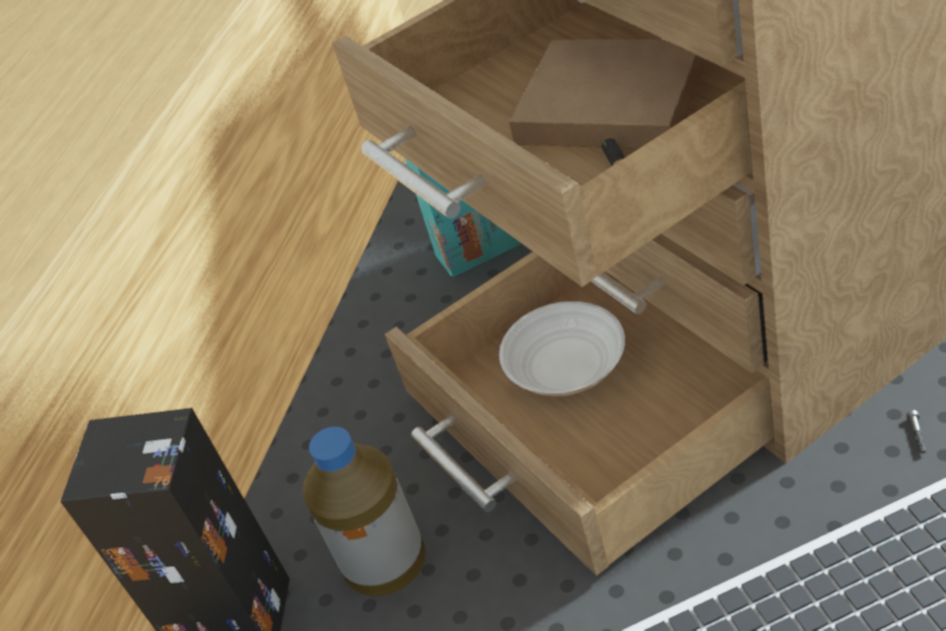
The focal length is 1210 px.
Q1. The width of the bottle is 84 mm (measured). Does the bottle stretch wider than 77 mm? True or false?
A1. True

